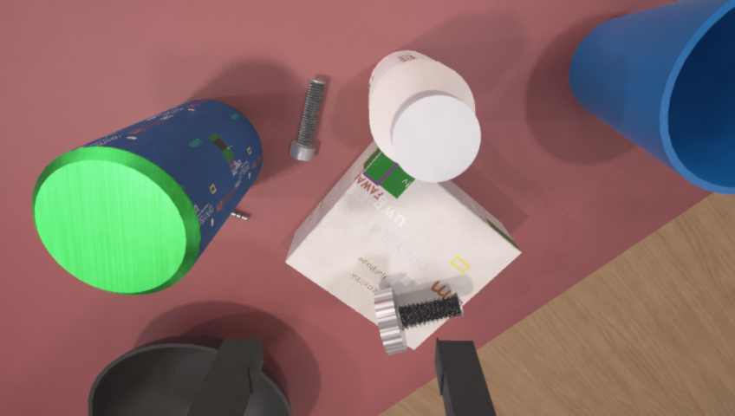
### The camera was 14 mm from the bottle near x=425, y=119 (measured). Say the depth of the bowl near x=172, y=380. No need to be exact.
35 centimetres

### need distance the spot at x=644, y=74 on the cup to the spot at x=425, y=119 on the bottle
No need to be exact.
10 centimetres

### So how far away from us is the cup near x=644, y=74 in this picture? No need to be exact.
18 centimetres

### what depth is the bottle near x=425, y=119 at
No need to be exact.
About 14 centimetres, going by the photo. Is 14 mm a typo?

